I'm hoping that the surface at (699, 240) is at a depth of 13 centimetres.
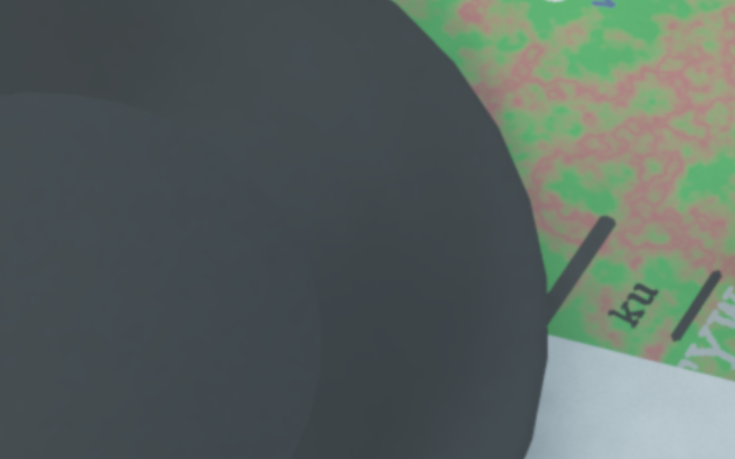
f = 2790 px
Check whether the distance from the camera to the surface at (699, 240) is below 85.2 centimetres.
Yes
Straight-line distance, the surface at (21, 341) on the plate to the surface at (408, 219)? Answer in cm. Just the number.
9.8
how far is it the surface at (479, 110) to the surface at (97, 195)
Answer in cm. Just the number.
9.7
